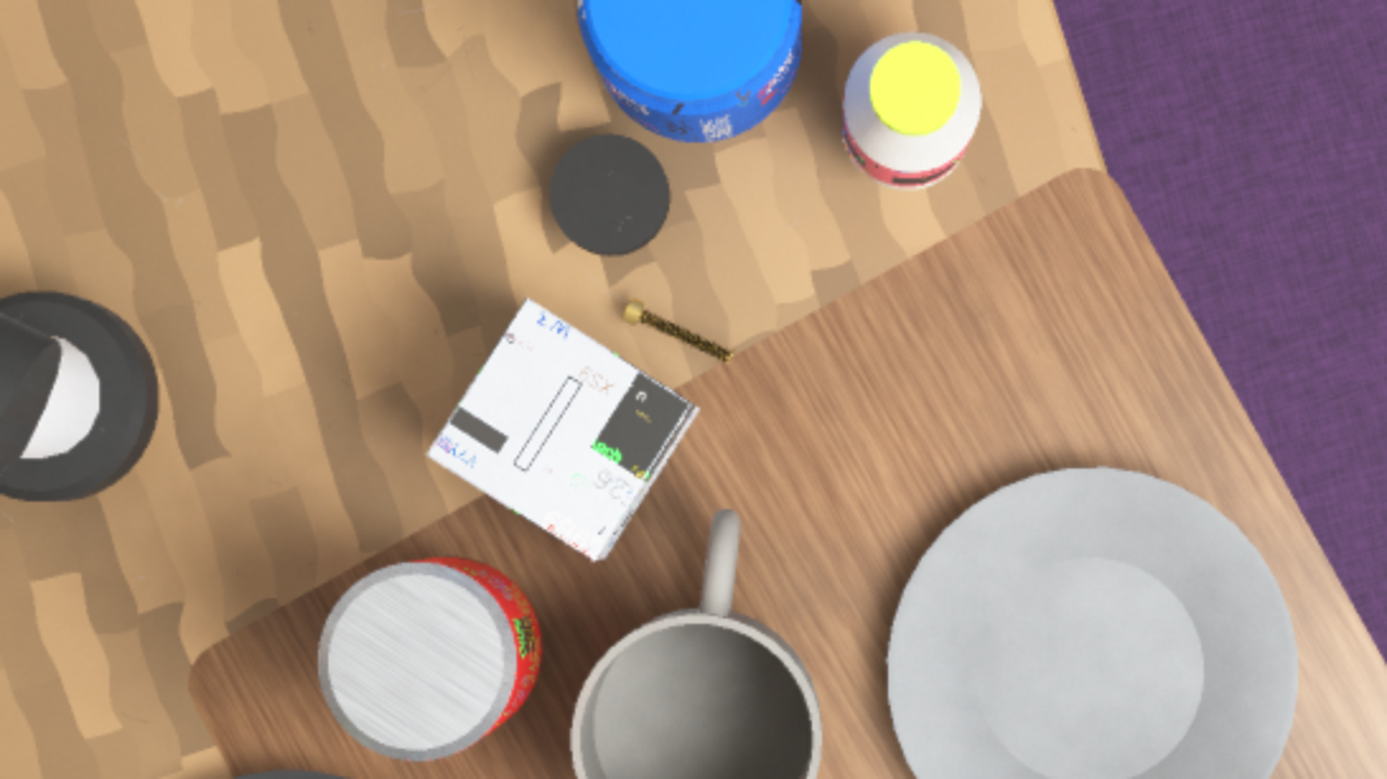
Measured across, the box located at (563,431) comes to 0.07 m.
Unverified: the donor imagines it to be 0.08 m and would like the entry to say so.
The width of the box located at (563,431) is 0.07 m.
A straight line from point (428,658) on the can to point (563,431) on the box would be 0.1 m long.
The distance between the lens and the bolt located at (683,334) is 1.35 m.
